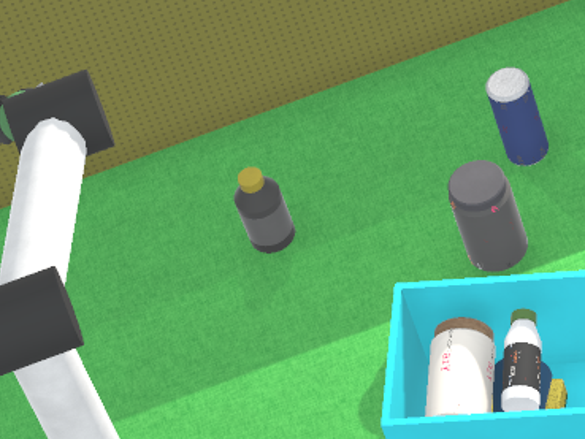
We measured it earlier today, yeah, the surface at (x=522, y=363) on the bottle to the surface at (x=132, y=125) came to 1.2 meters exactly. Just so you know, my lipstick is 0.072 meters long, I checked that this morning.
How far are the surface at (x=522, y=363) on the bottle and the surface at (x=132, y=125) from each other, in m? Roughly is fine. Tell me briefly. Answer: Using the given value, 1.2 meters.
